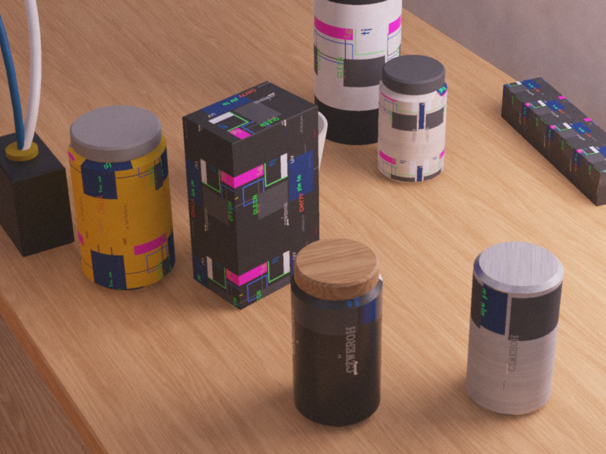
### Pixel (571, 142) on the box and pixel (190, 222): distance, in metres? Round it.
About 0.39 m.

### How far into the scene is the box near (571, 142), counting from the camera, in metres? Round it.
About 1.34 m.

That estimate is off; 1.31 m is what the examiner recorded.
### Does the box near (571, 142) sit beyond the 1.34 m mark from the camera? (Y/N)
N.

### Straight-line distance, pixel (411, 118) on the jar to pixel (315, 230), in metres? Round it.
About 0.17 m.

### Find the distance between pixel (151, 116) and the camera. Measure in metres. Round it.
About 1.15 m.

